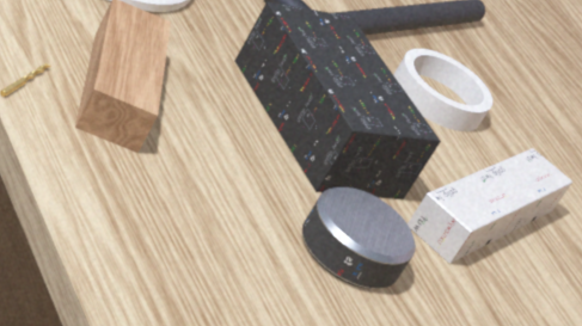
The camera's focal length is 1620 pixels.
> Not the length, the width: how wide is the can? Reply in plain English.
About 0.3 ft across.
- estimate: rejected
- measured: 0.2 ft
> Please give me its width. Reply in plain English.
I'll go with the given 0.2 ft.
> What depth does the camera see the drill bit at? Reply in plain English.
3 ft.
